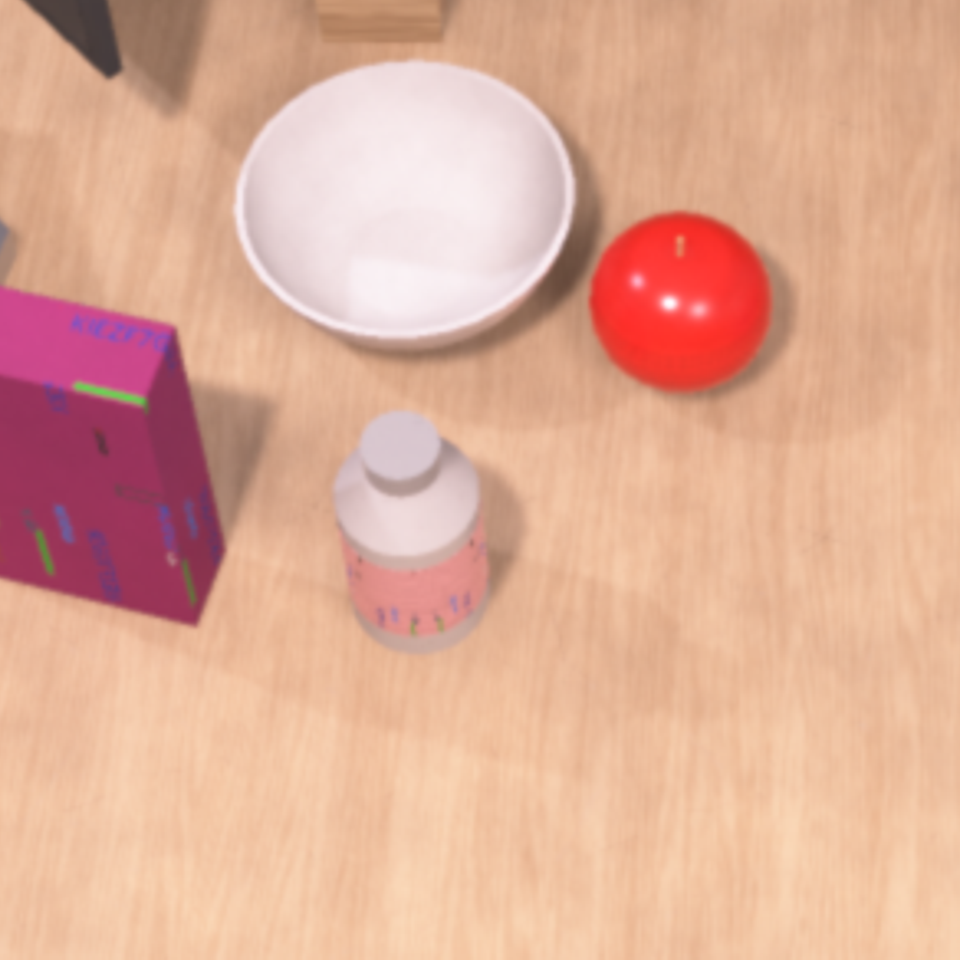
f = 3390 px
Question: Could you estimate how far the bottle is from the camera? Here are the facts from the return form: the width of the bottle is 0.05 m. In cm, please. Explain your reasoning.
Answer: Real size ≈ 5.0 cm (given)
Endpoints: (344, 543), (480, 520)
Size in pixels = √((480 − 344)² + (543 − 520)²) = 138 px
Depth = focal length × real size / size in pixels = 3390 × 5.0 / 138 = 122.8 cm
